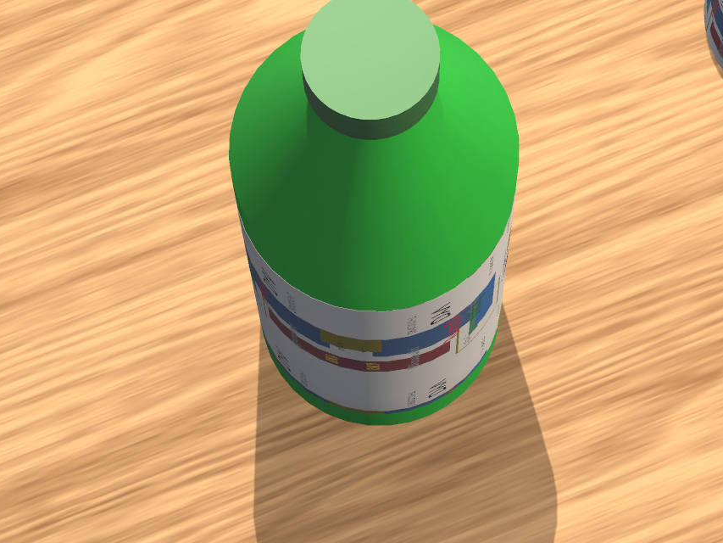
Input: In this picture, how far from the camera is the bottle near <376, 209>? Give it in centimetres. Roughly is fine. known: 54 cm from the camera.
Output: 54 cm.
